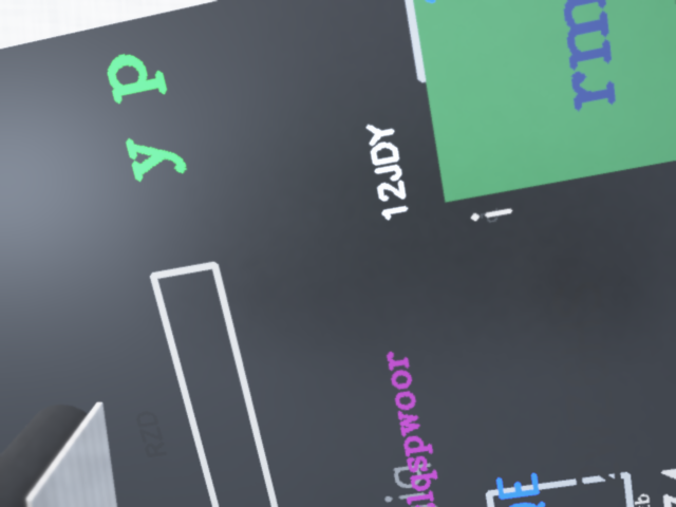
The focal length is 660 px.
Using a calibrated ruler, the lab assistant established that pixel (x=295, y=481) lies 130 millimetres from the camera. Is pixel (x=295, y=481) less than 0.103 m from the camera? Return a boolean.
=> false
